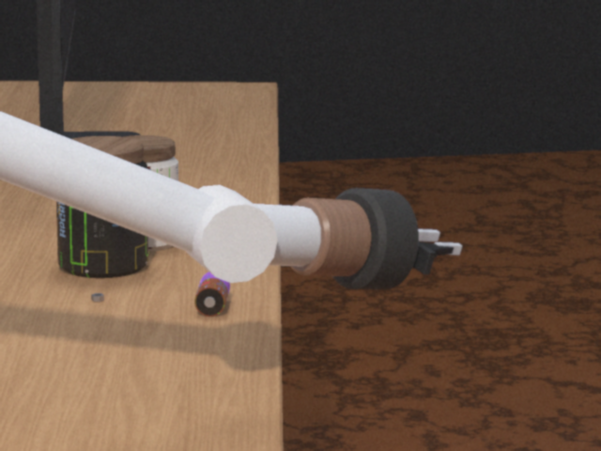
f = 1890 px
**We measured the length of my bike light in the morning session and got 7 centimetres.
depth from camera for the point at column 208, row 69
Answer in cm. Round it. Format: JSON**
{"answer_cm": 530}

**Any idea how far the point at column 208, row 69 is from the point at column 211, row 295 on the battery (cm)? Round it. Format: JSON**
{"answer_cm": 377}

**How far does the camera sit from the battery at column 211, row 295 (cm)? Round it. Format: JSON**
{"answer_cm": 157}

